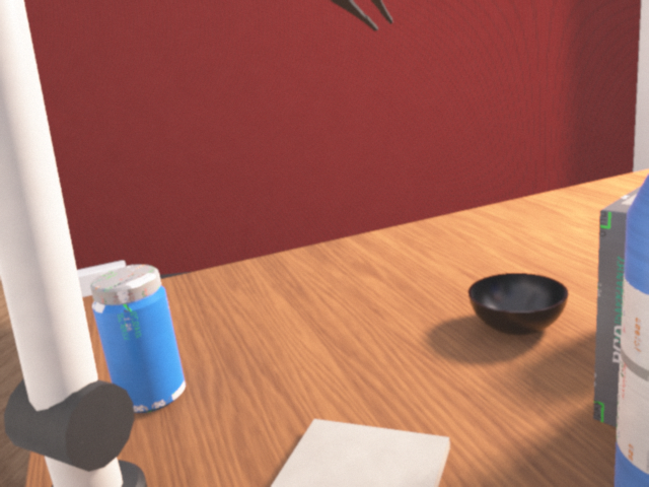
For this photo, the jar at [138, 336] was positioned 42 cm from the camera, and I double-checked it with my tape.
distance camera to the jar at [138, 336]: 42 cm
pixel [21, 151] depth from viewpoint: 26.7 cm
